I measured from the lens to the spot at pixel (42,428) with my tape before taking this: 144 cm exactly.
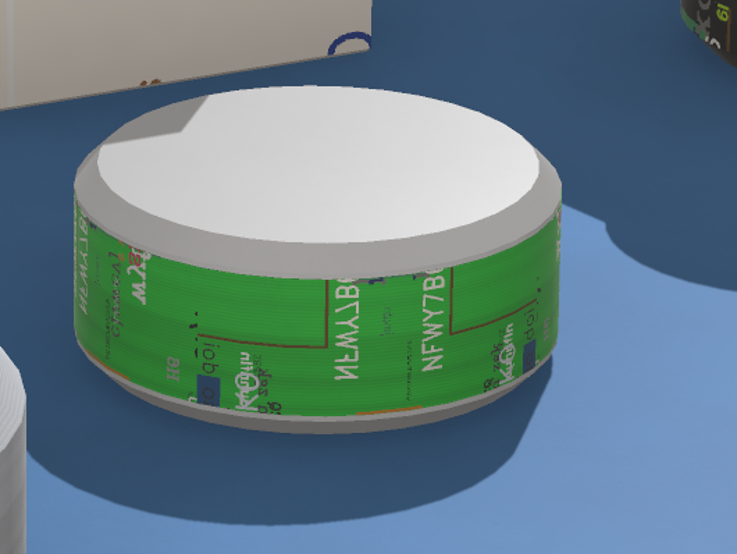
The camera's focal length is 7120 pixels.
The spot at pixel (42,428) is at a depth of 144 cm.
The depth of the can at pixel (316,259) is 142 cm.
